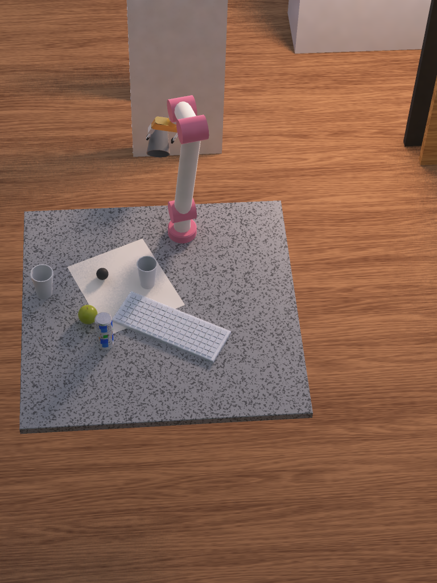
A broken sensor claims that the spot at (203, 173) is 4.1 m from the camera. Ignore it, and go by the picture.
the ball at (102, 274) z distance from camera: 4.01 m.
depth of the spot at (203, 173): 5.46 m.
